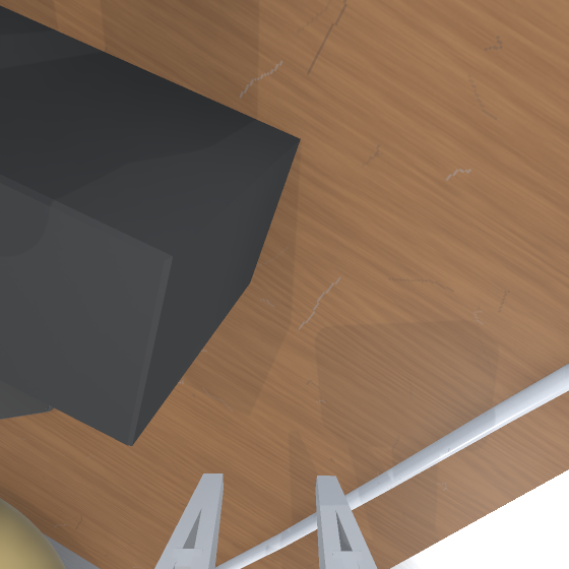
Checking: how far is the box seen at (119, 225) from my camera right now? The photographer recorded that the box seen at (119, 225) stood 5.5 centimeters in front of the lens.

5.5 centimeters

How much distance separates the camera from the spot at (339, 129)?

Approximately 9.4 centimeters

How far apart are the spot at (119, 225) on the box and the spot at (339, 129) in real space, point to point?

Approximately 5.5 centimeters

